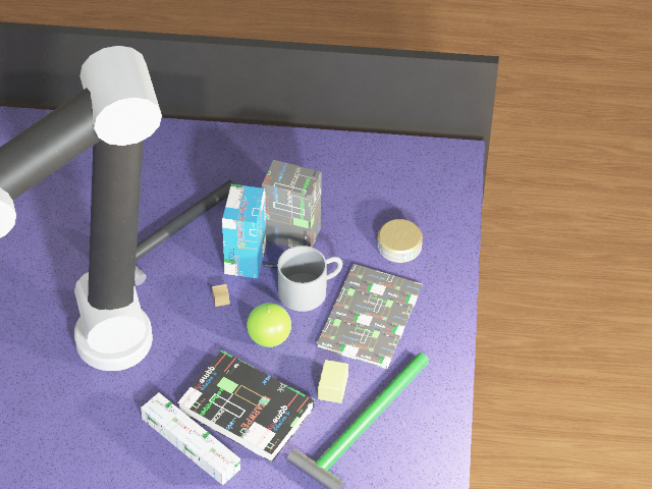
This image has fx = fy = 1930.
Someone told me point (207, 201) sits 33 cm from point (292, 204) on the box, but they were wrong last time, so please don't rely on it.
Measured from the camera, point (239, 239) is 356 cm away.
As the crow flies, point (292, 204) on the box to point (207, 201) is 22 cm.
